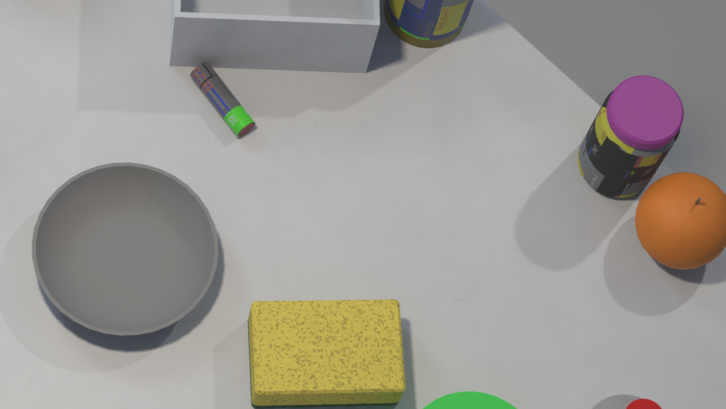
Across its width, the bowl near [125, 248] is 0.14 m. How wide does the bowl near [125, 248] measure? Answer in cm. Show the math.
Actual size ≈ 14.0 cm (your figure)
There's nothing to calculate: the width is 14.0 cm.
